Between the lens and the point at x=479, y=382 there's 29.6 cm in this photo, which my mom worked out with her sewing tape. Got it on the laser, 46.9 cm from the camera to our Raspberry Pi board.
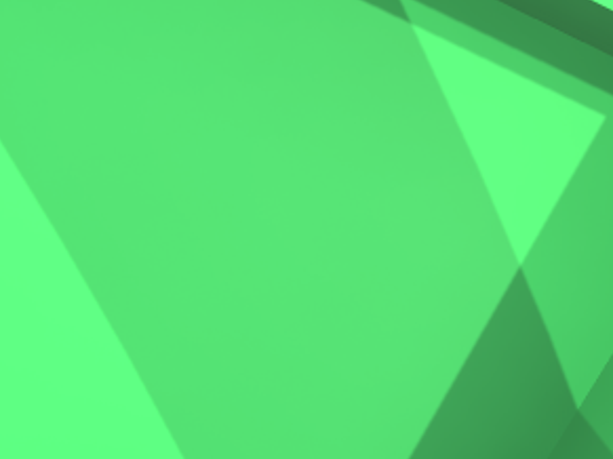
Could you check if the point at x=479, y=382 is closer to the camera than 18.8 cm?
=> No.
